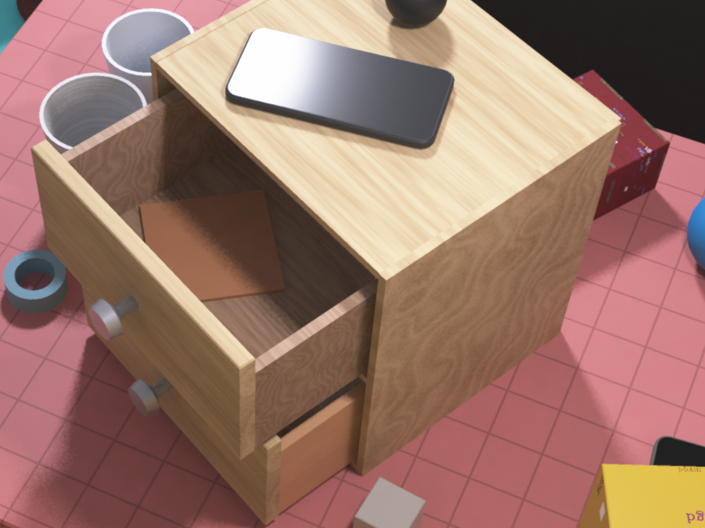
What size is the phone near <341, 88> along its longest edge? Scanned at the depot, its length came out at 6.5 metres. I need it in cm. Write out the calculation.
6.5 metres can't be right, so I'll go by the picture.
Distance ≈ 99.4 cm
Edge pixels: (237, 62), (445, 112)
Span in pixels = sqrt((445 - 237)^2 + (112 - 62)^2) = 214 px
Focal length ≈ 1510 px
Actual span = distance * span in pixels / focal length = 99.4 * 214 / 1510 = 14.1 cm
